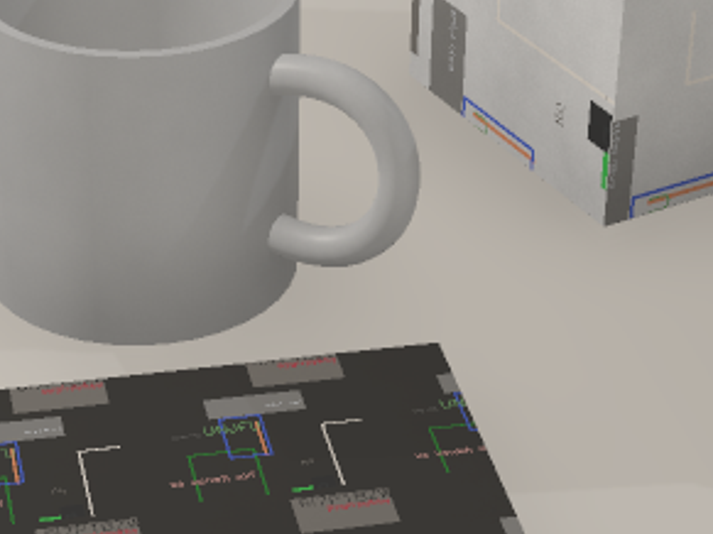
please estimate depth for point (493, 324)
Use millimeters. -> Its depth is about 603 millimetres.
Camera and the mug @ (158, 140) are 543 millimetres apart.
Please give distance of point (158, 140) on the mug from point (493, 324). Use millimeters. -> It comes to 95 millimetres.
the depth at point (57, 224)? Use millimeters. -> That's 558 millimetres.
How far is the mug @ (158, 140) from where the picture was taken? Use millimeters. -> You said it's 543 millimetres.
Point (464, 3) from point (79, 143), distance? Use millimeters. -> Straight line: 146 millimetres.
